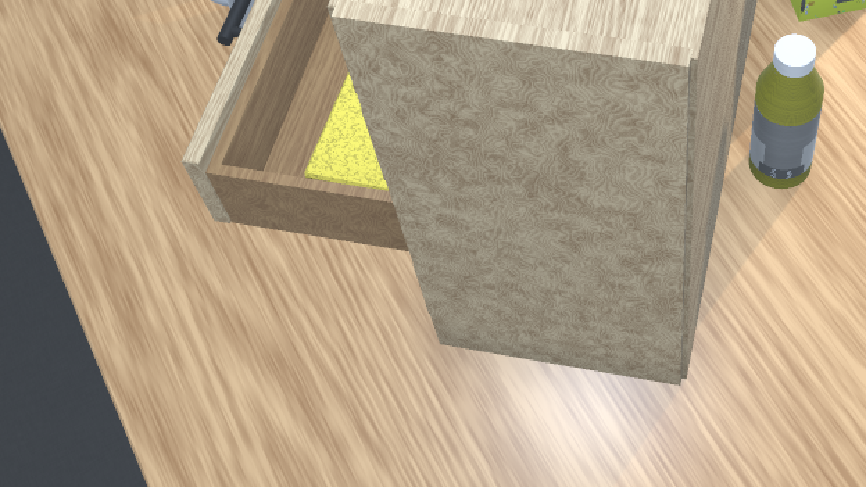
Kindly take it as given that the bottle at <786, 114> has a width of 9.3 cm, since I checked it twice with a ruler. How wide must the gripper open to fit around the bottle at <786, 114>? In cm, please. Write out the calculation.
True size = 9.3 cm (given)
There's nothing to calculate: the width is 9.3 cm.
